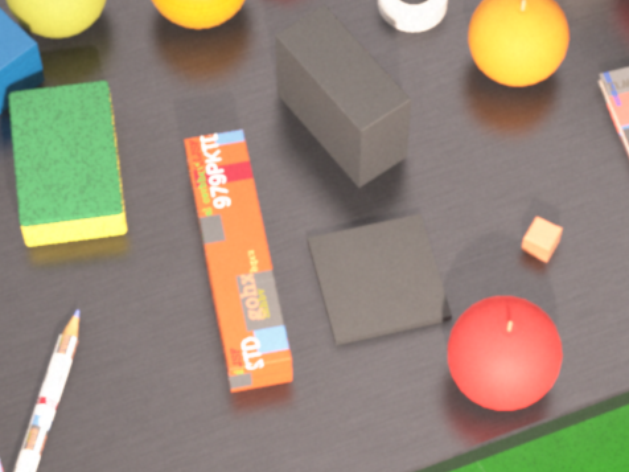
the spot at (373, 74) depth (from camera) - 1.39 m
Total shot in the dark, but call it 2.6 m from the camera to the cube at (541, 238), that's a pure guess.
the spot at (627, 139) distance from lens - 1.45 m
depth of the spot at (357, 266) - 1.4 m
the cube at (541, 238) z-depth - 1.4 m
